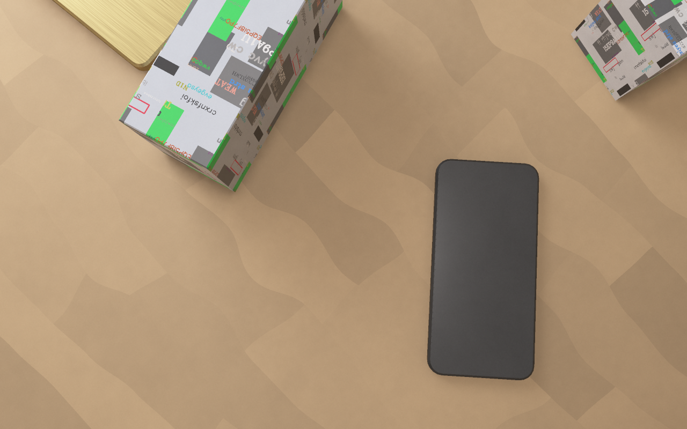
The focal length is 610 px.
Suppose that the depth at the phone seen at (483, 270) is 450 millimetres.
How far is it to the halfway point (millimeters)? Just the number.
225
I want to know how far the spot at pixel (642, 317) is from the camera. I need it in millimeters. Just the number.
454
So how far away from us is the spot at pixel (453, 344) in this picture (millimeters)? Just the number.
444
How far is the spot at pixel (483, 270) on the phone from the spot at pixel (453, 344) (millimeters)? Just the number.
59
